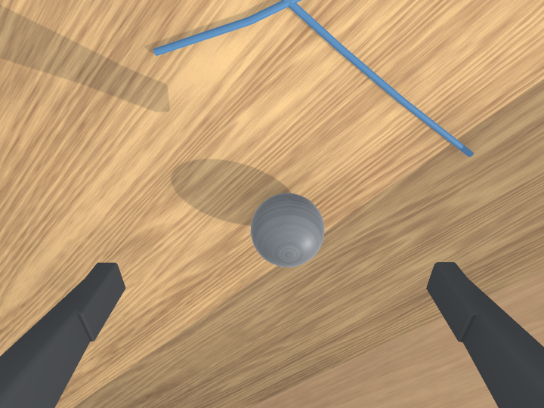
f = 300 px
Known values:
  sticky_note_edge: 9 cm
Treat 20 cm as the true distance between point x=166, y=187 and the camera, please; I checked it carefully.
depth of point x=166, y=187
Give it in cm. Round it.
20 cm
